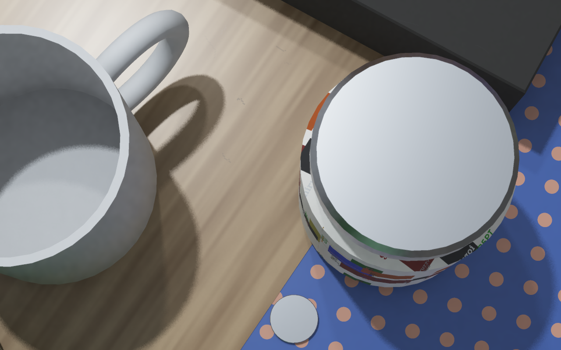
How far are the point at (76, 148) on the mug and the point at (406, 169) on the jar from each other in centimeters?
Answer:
about 15.7 cm
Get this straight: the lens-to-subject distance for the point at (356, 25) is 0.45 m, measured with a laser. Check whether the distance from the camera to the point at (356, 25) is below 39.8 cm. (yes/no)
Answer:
no
